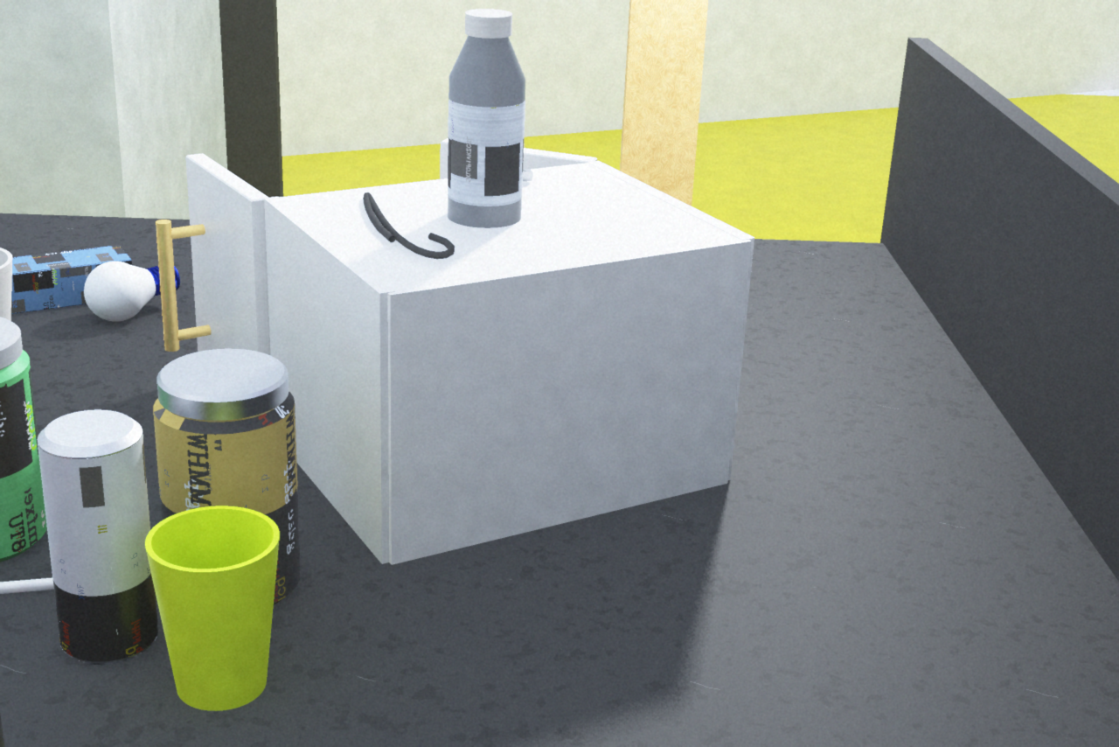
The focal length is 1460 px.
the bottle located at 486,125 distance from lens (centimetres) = 93.3
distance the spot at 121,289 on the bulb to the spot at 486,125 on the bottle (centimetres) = 44.8
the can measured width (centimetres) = 5.1
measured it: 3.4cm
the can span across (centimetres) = 3.4
